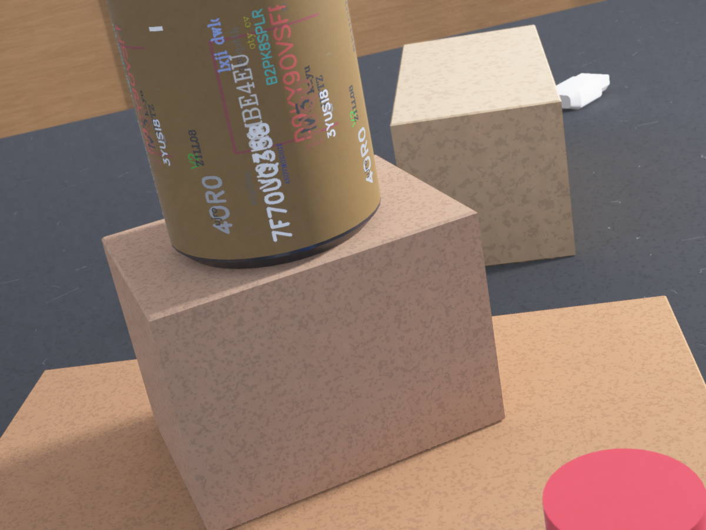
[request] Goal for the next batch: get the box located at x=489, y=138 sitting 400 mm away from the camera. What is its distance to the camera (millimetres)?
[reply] 519 mm
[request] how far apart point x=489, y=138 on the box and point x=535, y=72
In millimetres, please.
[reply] 65 mm
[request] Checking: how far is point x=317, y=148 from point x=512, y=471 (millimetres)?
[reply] 114 mm
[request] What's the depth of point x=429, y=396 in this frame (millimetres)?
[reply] 323 mm
